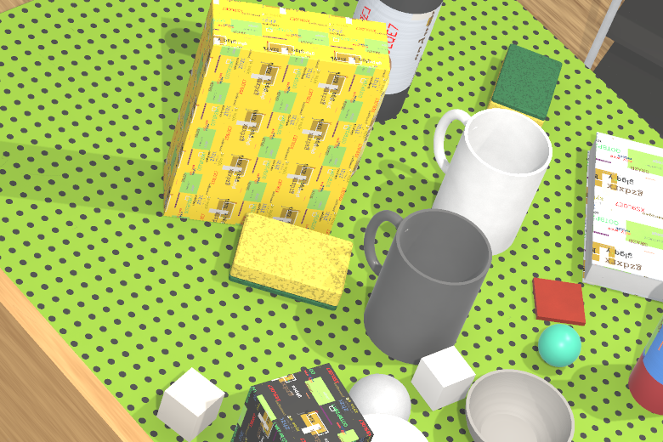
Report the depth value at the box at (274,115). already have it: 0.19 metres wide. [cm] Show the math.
True span = 19.0 cm (as stated)
Edges: (181, 105), (366, 132)
Apparent span = sqrt((366 - 181)^2 + (132 - 105)^2) = 187 px
Focal length: about 2370 px
Depth = focal length * true span / apparent span = 2370 * 19.0 / 187 = 240.8 cm
